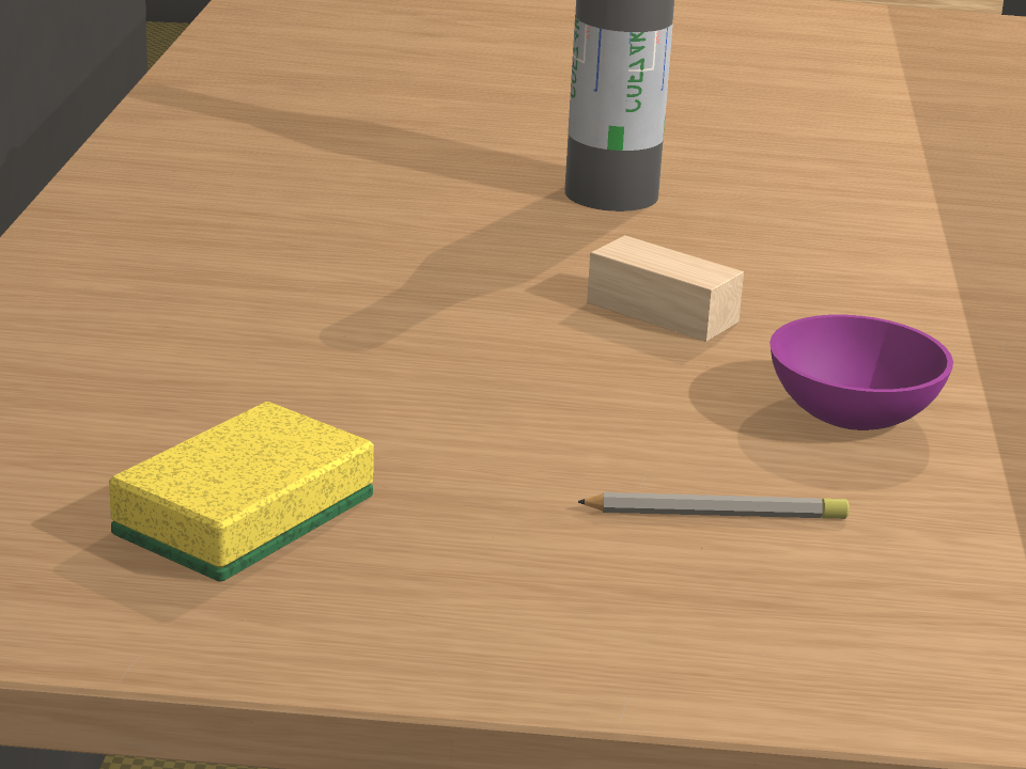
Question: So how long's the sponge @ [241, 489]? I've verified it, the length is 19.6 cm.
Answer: 19.6 cm

